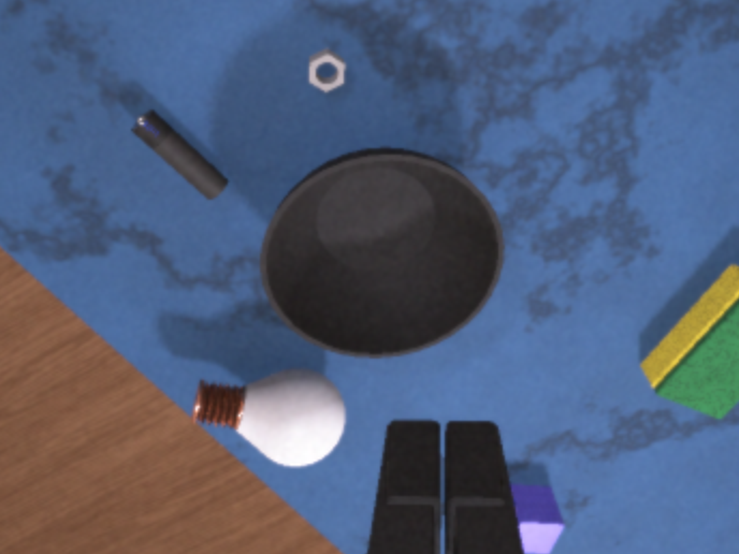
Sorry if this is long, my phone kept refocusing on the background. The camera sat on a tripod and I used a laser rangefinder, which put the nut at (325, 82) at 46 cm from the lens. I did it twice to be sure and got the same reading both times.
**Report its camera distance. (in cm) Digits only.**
46

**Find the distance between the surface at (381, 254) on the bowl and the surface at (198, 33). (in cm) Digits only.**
19.6

